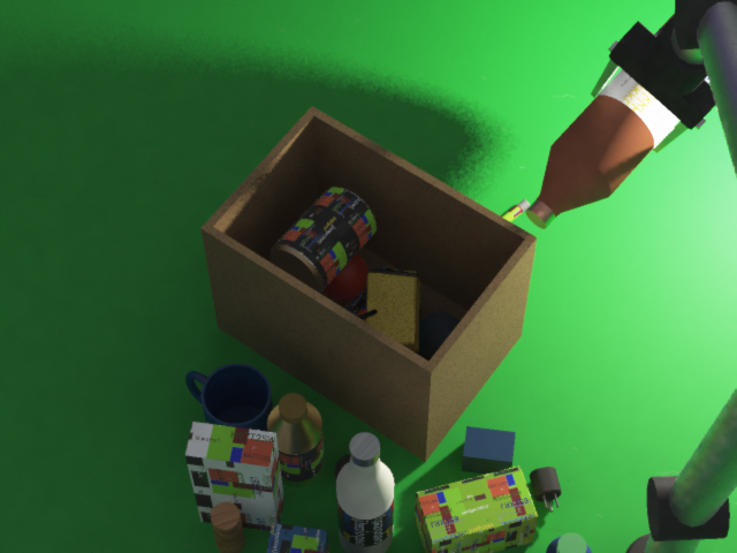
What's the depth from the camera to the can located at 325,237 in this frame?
Approx. 1.78 meters
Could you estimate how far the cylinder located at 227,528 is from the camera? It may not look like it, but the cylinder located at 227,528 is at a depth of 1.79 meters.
1.79 meters
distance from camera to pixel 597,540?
Approx. 1.87 meters
